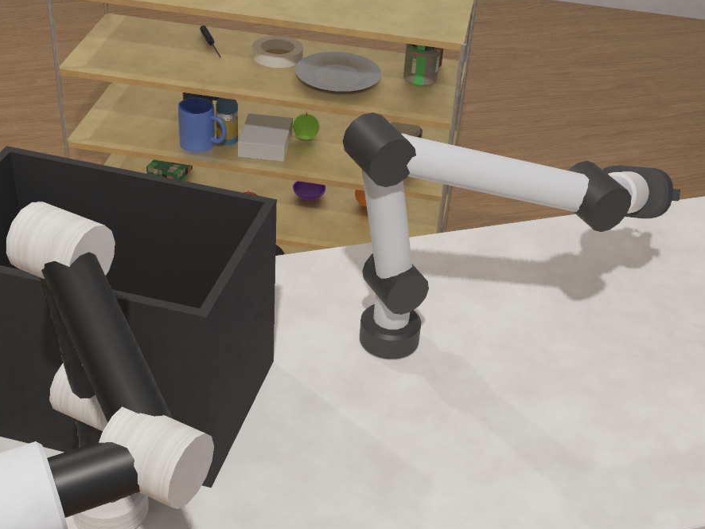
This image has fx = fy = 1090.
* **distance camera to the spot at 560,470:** 44.5 inches
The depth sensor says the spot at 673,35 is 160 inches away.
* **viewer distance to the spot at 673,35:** 160 inches
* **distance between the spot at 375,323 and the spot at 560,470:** 10.7 inches
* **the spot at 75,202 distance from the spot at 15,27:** 111.7 inches
